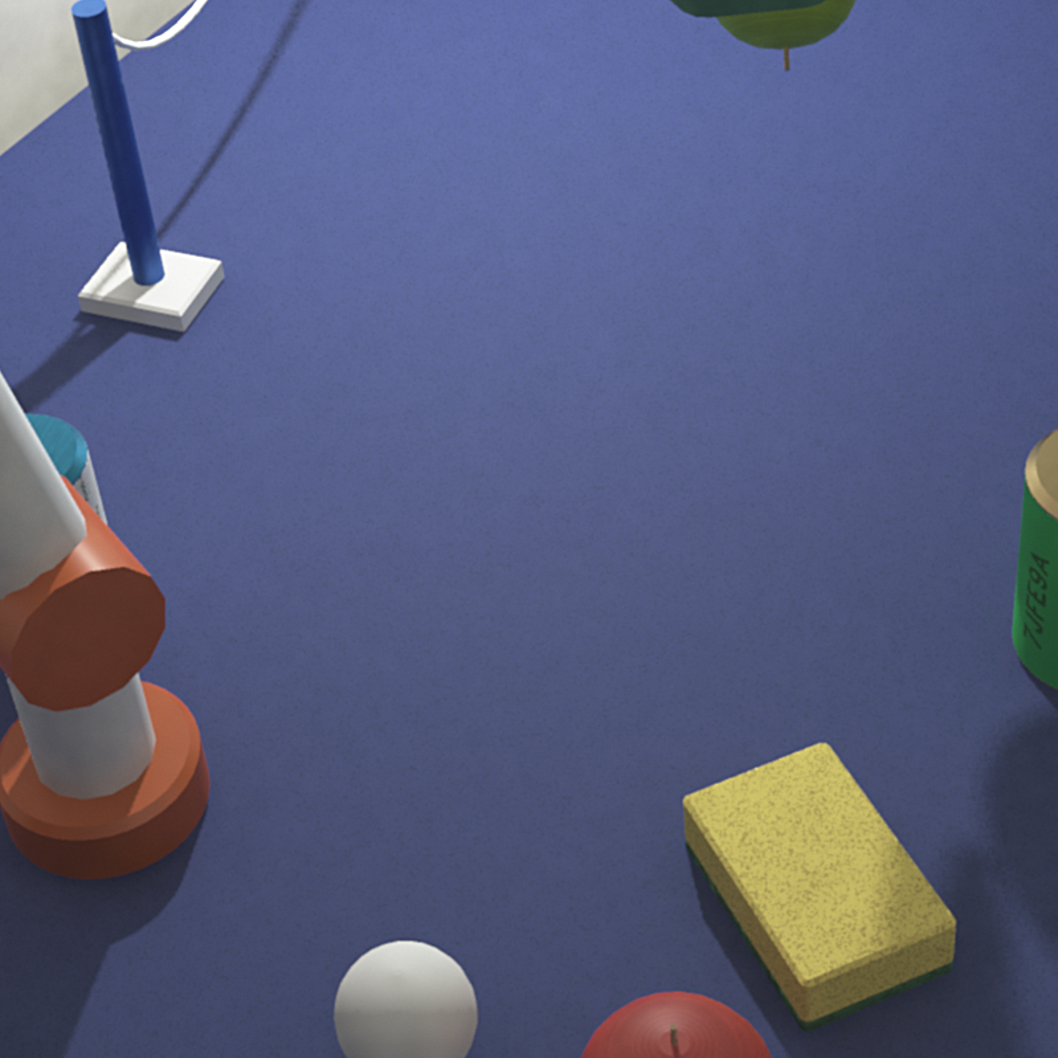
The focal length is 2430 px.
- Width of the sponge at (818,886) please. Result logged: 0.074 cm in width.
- About 0.074 m, going by the photo. Is 0.074 cm a typo?
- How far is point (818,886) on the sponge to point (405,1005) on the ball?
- 0.177 m
